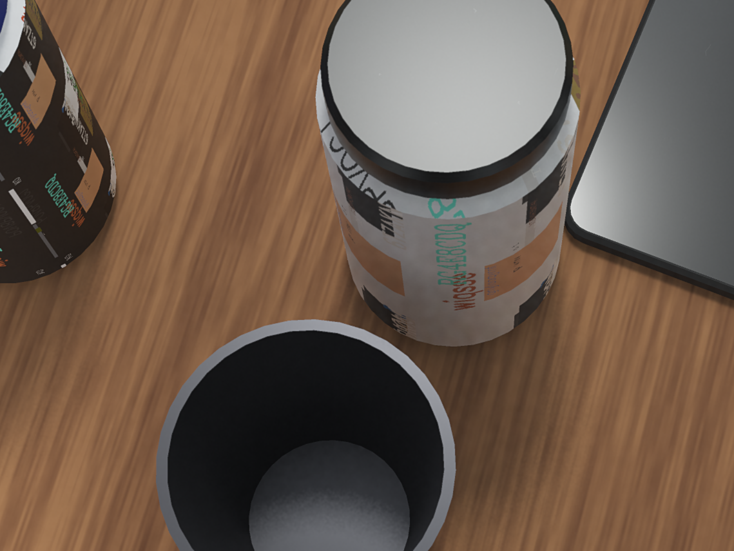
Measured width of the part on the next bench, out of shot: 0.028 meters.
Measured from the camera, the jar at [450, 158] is 0.426 meters away.
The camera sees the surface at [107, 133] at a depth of 0.589 meters.
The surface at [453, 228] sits 0.449 meters from the camera.
